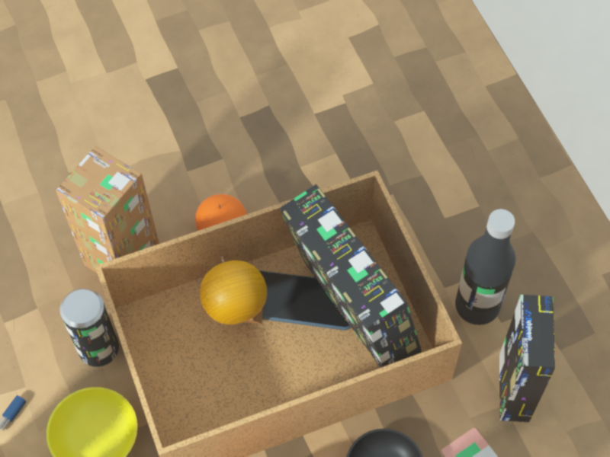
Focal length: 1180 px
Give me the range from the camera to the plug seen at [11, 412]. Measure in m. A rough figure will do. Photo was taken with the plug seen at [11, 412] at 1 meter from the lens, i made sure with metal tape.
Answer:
1 meter
